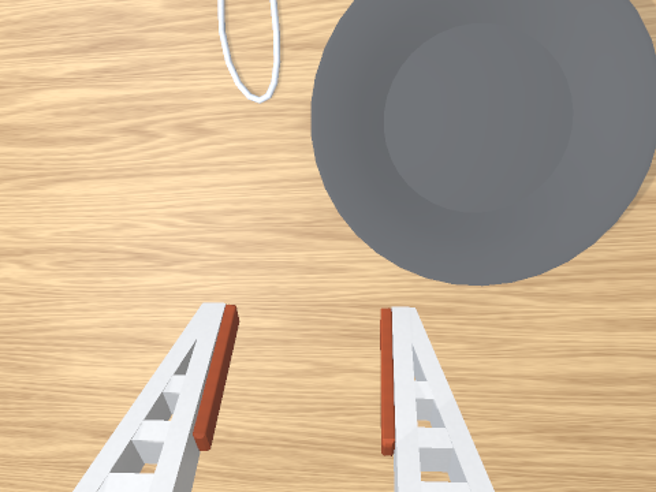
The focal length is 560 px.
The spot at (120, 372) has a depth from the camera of 0.4 metres.
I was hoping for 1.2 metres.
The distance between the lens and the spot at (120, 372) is 0.4 metres.
